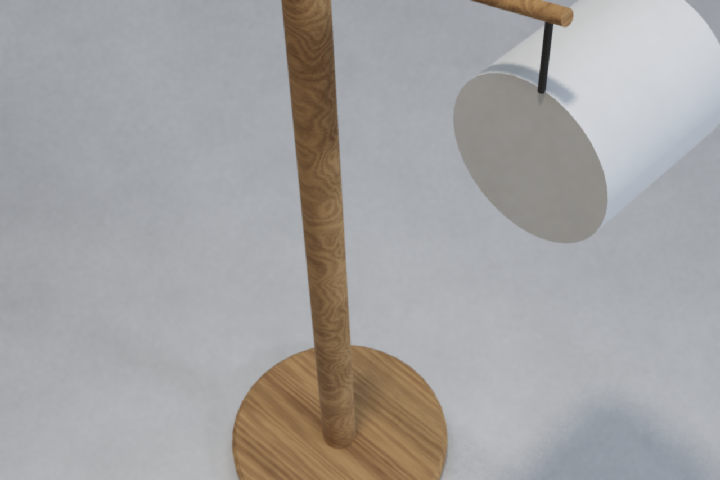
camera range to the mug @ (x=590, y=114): 606 mm
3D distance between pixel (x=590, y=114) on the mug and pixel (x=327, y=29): 156 mm
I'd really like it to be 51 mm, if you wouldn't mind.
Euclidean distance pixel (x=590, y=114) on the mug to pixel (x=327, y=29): 156 mm
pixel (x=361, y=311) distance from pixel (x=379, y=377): 69 mm
